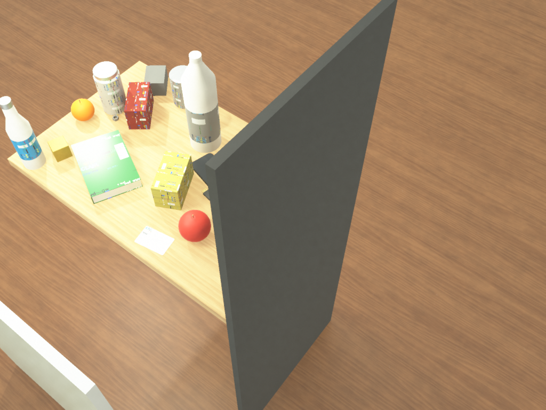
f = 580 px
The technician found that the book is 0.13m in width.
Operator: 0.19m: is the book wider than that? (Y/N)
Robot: N
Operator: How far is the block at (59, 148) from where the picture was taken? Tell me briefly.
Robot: Along the camera's viewing axis, the block at (59, 148) is 1.54m out.
